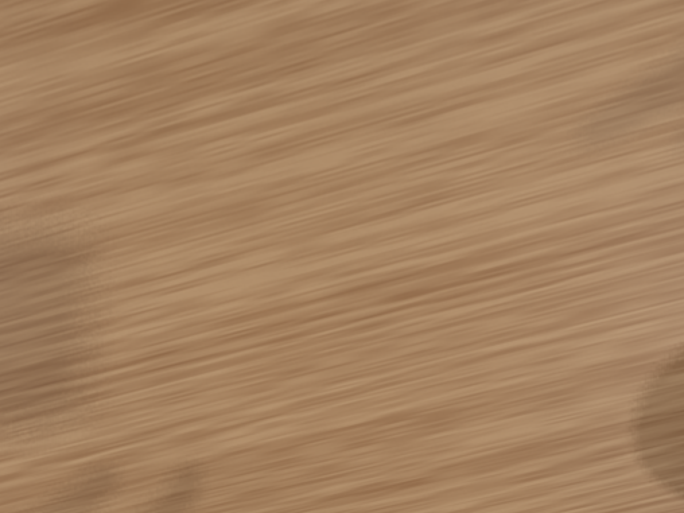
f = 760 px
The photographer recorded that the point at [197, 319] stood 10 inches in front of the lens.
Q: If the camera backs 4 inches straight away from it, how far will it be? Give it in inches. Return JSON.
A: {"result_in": 14}
